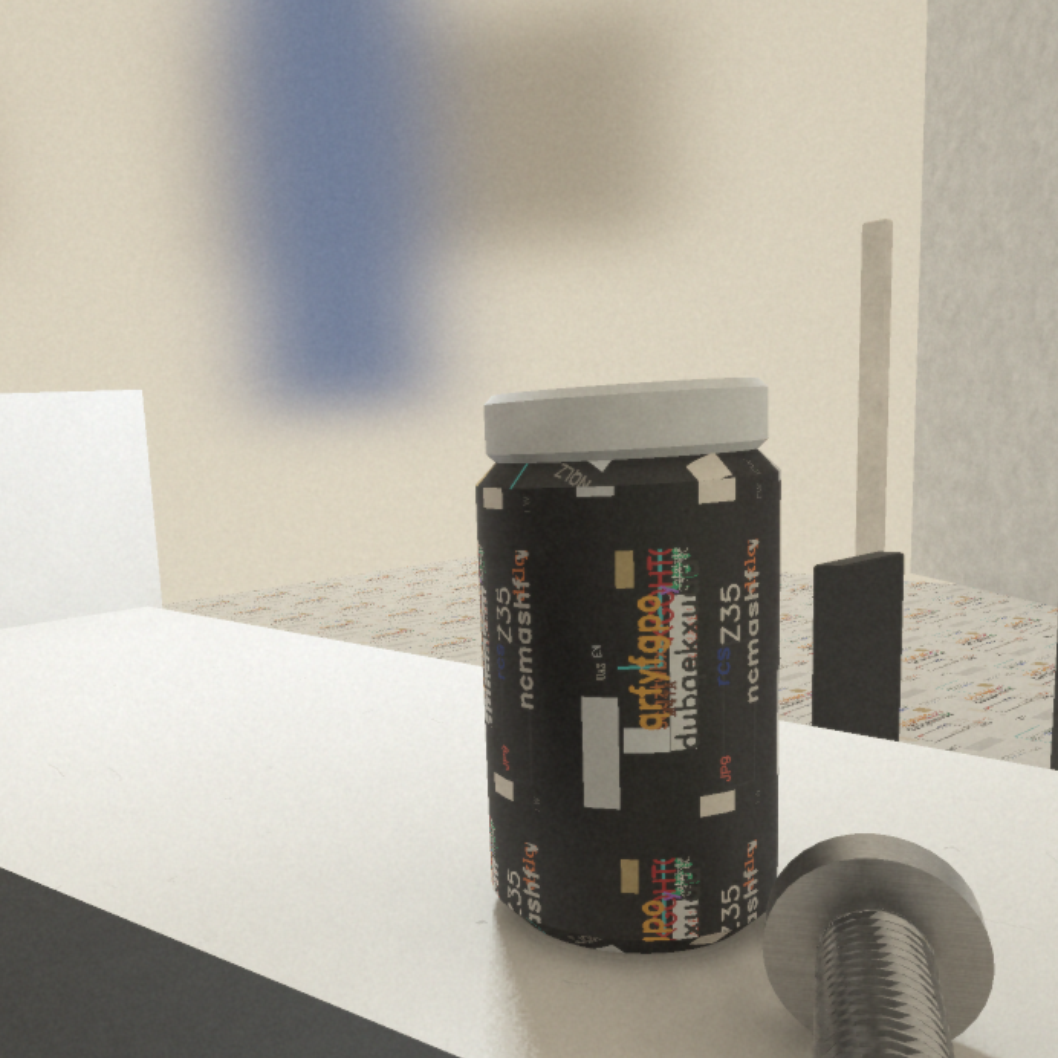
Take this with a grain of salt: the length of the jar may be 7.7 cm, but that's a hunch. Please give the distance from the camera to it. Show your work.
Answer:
Physical size ≈ 12.1 cm
Endpoints: (623, 383), (647, 953)
Apparent size = √((647 − 623)² + (953 − 383)²) = 571 px
Focal length ≈ 1120 px
Depth = focal length × physical size ÷ apparent size = 1120 × 12.1 ÷ 571 = 23.7 cm
